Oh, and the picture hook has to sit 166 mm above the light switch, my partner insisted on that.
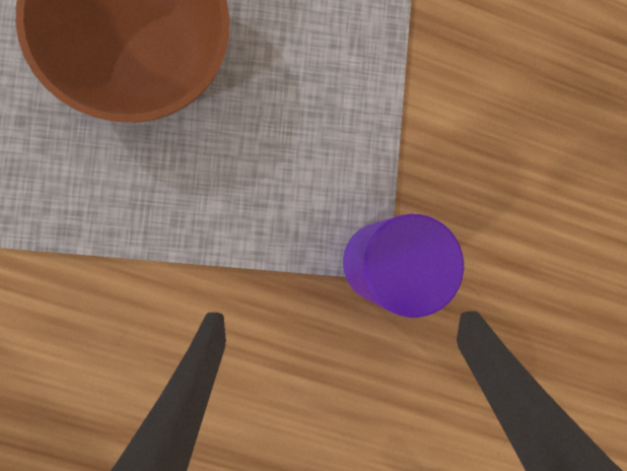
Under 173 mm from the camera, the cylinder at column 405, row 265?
Yes
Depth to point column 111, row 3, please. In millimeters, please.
182
